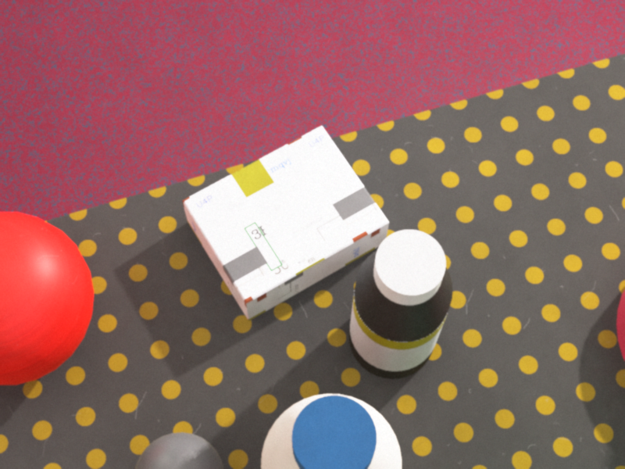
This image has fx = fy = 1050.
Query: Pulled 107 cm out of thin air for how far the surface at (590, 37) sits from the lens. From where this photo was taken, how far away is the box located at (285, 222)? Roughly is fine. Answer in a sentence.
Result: The depth is 54 cm.
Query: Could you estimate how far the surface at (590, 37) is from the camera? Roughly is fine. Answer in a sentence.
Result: It's about 144 cm away.
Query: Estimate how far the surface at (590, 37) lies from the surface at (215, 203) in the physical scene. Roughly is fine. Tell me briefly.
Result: ~102 cm
